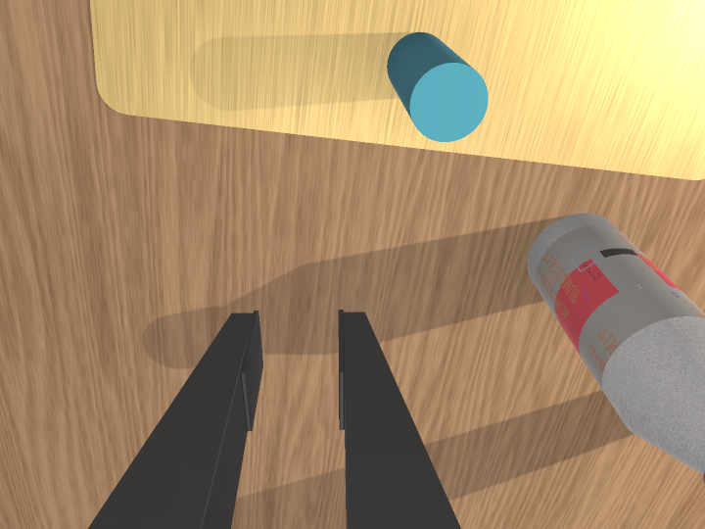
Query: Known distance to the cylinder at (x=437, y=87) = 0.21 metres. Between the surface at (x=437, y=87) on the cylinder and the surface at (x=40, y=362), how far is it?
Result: About 0.284 metres
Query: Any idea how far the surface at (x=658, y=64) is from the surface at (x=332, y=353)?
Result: About 0.235 metres
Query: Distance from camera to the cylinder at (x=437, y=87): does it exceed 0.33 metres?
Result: No
